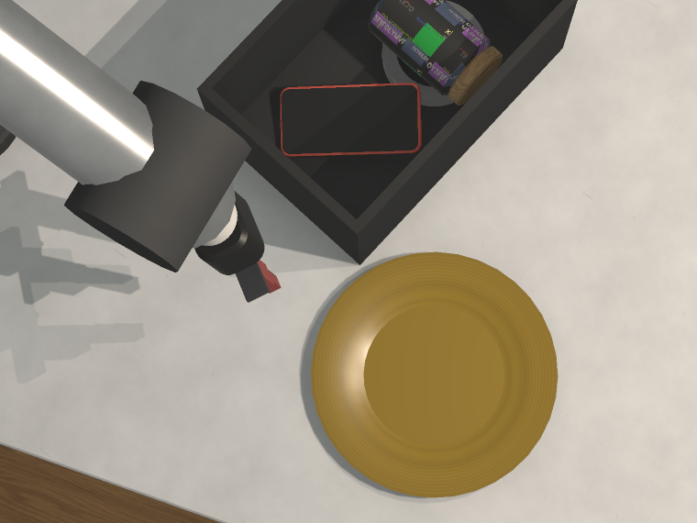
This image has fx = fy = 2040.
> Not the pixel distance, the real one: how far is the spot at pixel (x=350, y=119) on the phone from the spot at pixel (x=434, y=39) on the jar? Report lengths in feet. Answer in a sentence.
The distance is about 0.4 feet.
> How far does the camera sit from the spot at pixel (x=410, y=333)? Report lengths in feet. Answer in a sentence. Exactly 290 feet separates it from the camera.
290 feet can't be right. It looks like about 6.5 feet.
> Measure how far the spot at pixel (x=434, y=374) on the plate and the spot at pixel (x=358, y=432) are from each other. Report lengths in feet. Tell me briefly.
Straight line: 0.3 feet.
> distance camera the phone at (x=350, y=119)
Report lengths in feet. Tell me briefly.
Roughly 6.6 feet from the viewpoint.
